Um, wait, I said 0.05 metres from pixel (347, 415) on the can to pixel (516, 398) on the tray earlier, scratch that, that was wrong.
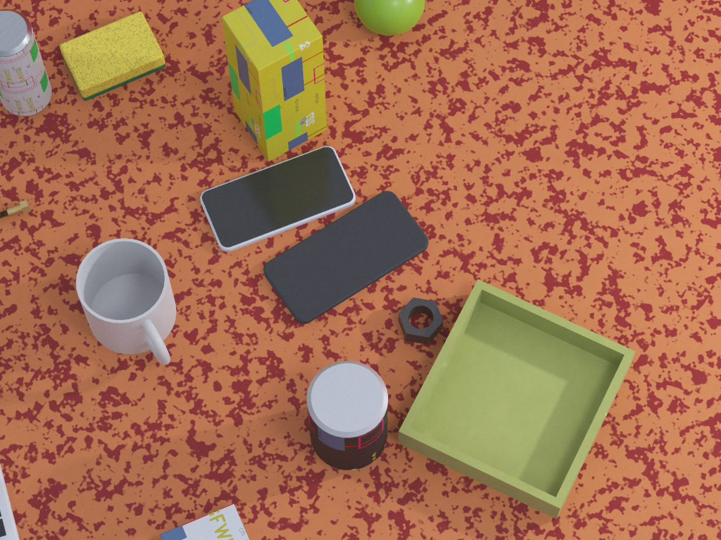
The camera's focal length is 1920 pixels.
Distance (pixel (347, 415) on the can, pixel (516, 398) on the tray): 0.2 metres
